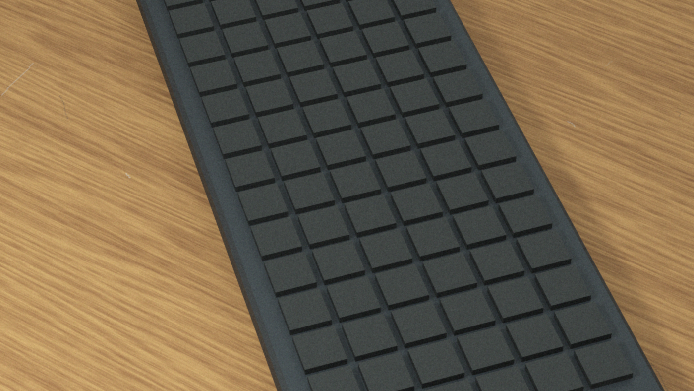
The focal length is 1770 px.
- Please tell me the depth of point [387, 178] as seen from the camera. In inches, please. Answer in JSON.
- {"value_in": 27.5}
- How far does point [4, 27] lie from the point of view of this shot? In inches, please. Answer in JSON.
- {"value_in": 31}
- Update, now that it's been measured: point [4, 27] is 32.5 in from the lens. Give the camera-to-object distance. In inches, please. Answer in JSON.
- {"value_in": 32.5}
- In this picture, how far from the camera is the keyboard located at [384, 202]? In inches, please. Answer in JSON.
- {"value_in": 28.4}
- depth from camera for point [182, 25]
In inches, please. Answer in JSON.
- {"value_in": 31.4}
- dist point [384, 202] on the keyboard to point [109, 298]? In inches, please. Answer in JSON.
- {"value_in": 4.7}
